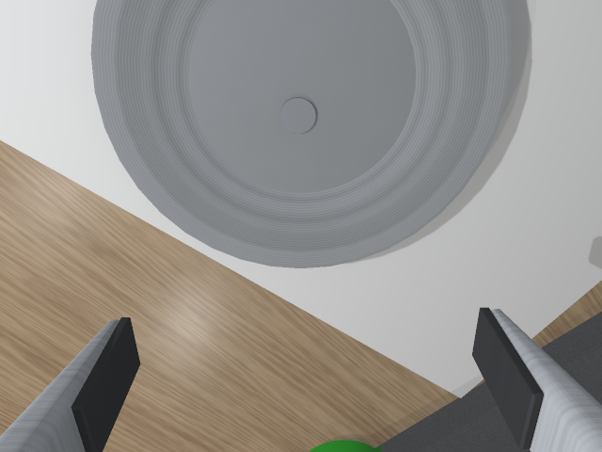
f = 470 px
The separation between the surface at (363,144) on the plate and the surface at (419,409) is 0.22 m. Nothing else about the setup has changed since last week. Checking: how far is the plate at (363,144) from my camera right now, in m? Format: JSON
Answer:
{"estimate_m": 0.26}
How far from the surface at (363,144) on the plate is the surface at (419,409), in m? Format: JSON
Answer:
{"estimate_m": 0.22}
